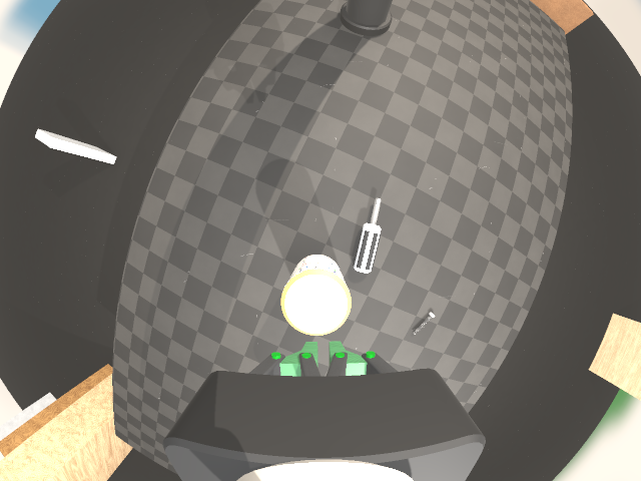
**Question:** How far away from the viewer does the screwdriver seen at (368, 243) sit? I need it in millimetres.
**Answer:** 320 mm

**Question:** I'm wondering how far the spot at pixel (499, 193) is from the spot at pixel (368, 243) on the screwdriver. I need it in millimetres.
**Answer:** 249 mm

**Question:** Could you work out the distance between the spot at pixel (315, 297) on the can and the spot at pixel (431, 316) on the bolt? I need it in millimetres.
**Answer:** 218 mm

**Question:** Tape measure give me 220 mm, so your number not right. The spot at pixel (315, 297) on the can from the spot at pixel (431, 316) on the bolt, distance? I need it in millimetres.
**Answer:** 220 mm

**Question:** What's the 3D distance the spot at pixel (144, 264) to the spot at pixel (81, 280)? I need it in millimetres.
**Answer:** 1359 mm

